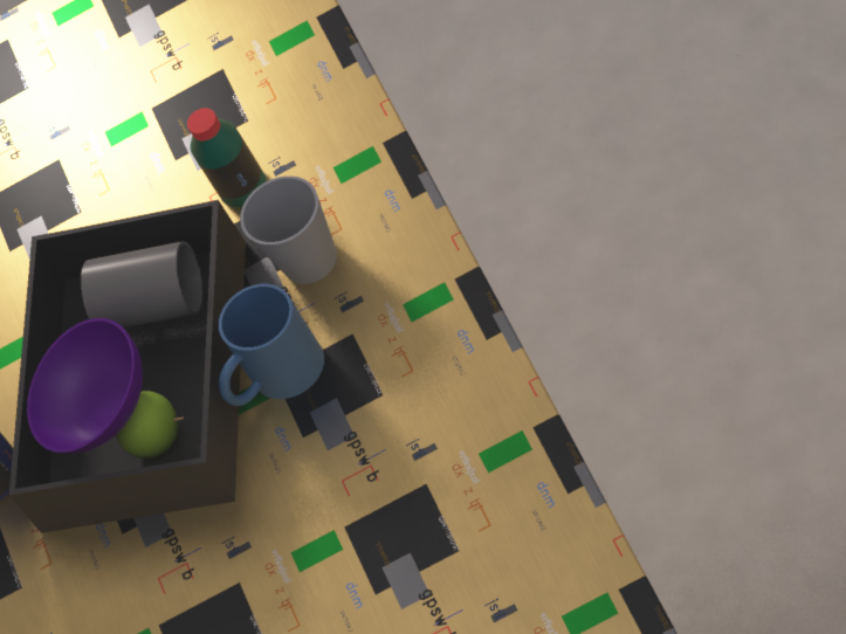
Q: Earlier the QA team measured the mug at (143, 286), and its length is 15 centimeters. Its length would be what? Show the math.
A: Physical size = 15.0 cm, as given
No estimate is needed, so the answer is 15.0 cm.
